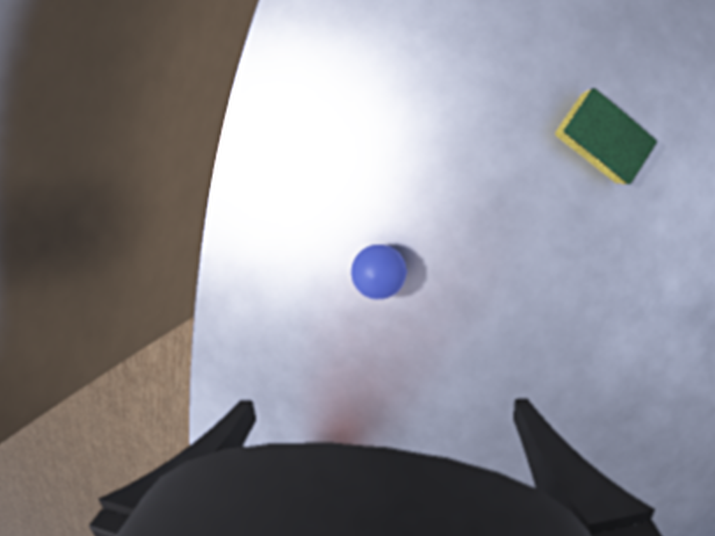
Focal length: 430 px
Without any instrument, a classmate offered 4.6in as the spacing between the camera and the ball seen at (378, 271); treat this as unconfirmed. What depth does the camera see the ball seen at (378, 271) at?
Around 16.1in
